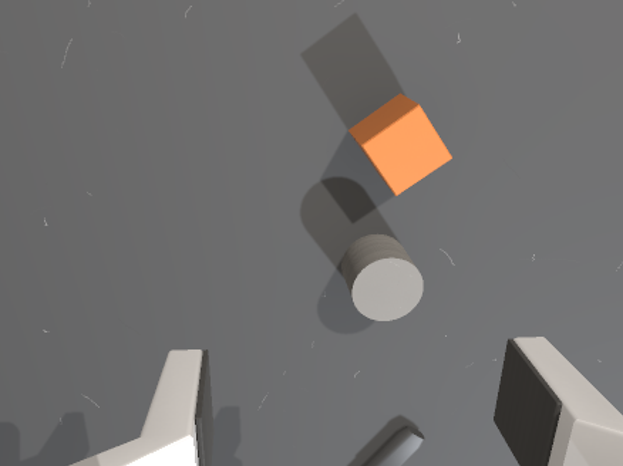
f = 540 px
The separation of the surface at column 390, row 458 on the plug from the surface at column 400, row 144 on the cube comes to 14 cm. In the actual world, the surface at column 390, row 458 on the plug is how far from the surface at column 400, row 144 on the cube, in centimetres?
14 centimeters
